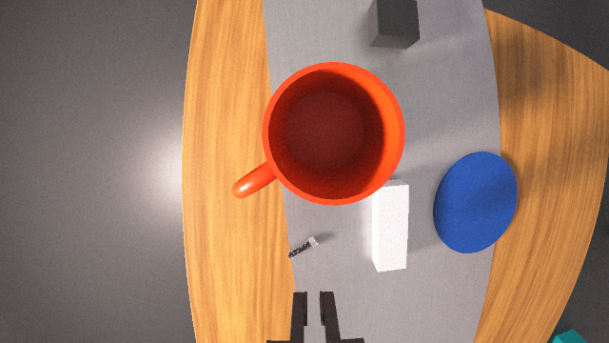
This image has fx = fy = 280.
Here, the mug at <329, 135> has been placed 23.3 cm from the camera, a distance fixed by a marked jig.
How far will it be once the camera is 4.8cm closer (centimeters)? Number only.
18.5
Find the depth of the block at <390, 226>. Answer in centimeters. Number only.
22.4
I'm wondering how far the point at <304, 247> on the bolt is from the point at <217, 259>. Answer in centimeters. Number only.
9
